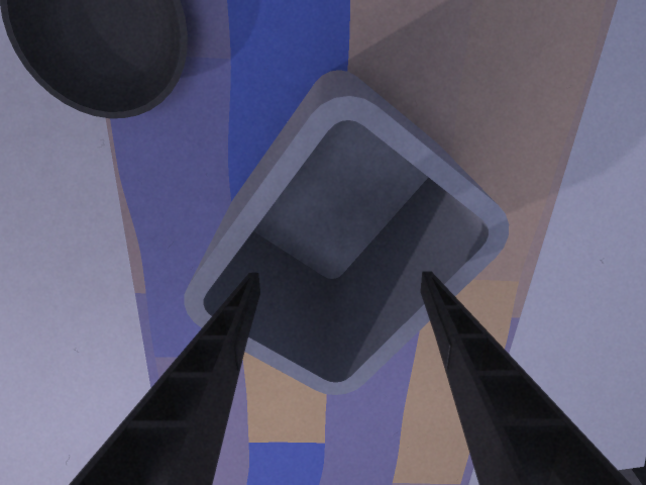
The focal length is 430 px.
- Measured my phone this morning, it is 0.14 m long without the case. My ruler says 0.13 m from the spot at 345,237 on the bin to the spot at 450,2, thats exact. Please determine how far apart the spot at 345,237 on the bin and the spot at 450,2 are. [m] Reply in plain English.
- It's 0.13 m.
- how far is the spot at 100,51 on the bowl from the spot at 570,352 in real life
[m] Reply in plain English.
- 0.34 m
